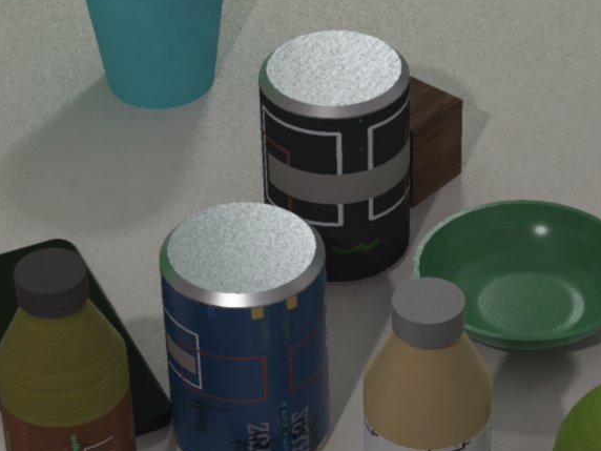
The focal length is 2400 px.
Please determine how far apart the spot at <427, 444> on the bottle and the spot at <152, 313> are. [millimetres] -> 250 mm
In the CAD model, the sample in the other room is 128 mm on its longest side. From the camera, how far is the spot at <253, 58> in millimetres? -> 1381 mm
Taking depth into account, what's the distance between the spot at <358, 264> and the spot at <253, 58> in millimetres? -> 219 mm
